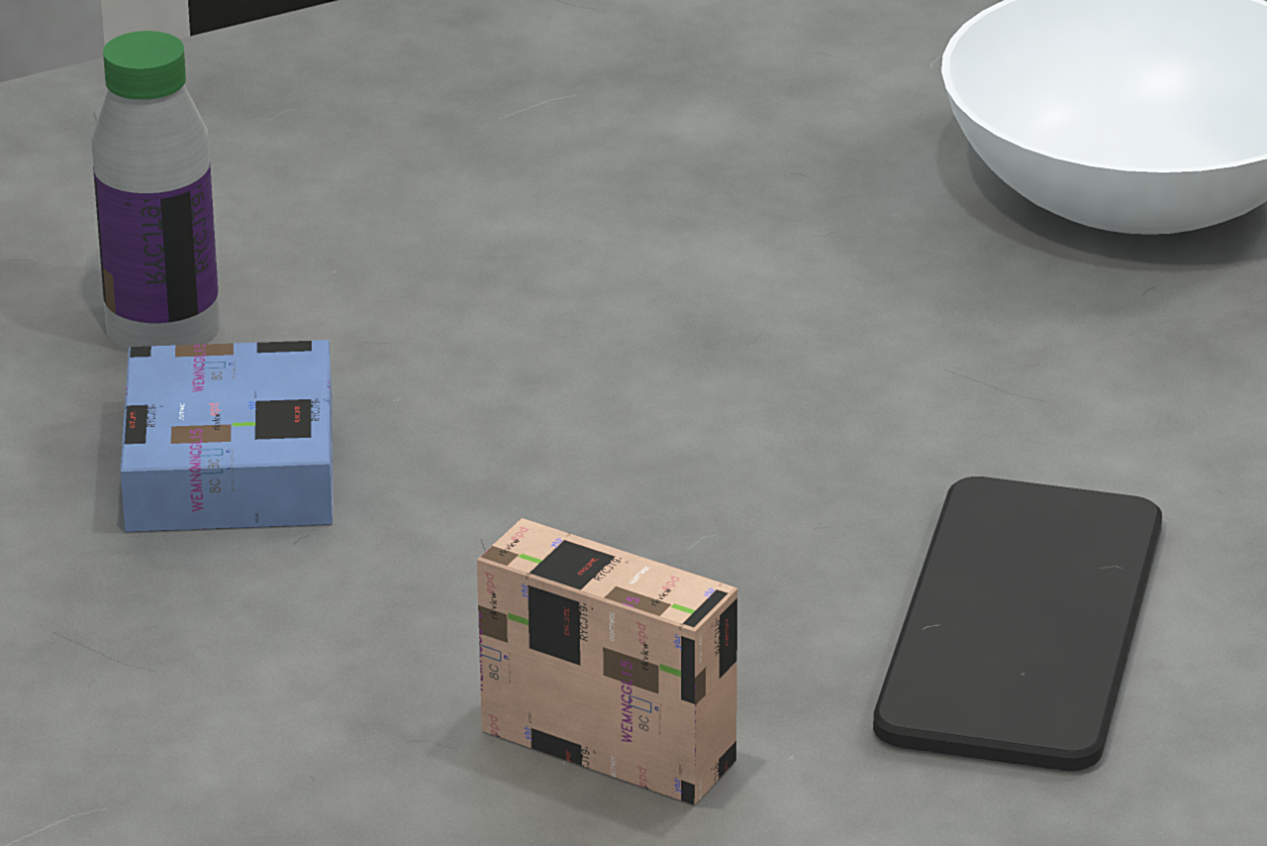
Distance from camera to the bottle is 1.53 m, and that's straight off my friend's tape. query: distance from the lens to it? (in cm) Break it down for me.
Distance from the camera ~ 153.0 cm (given)
No estimate is needed, so the answer is 153.0 cm.
